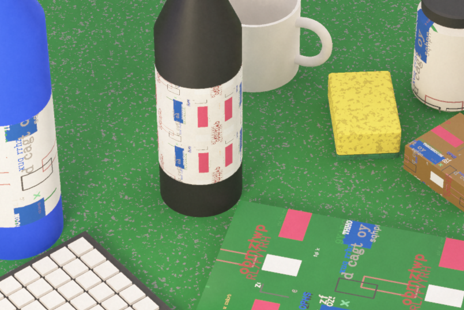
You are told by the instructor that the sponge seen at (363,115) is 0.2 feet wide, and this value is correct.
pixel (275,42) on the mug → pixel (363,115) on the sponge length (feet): 0.4
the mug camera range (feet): 5.6
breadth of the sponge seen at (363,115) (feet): 0.2
